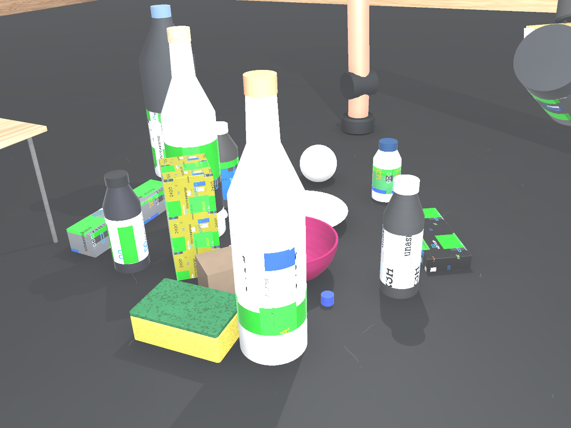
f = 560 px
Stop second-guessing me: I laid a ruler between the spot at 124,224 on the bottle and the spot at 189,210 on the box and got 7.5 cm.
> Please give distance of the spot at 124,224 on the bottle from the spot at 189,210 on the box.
7.5 cm
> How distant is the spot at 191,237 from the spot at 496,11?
About 202.2 cm
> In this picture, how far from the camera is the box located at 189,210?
About 55.6 cm
